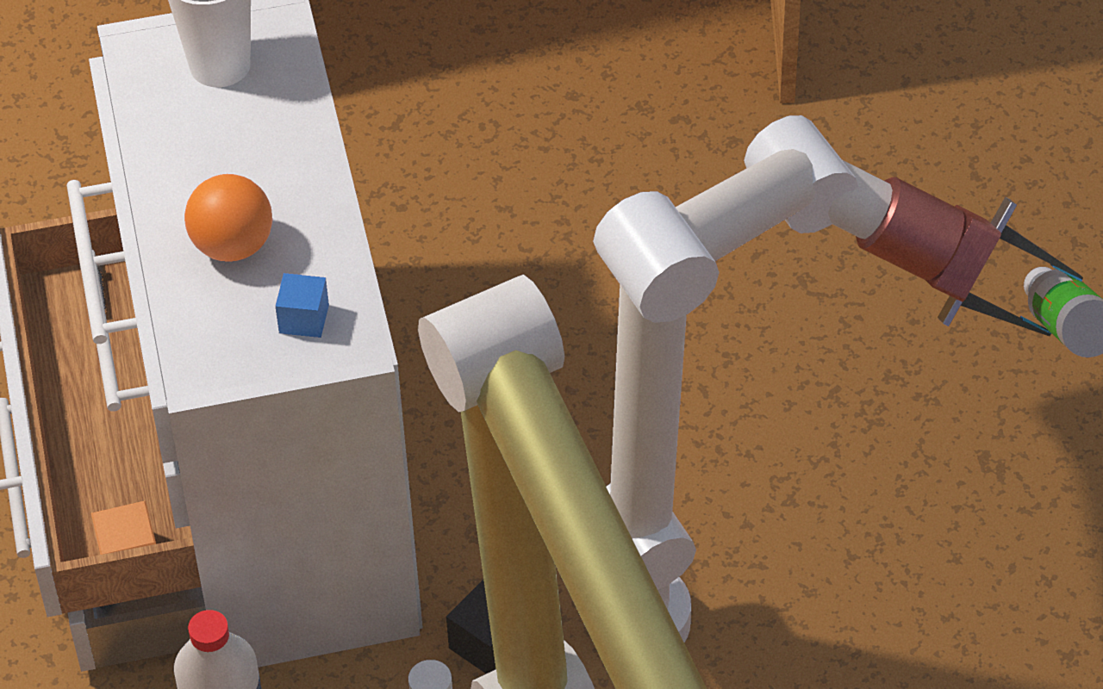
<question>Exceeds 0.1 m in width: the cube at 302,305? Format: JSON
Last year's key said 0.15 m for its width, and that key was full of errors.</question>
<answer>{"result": false}</answer>
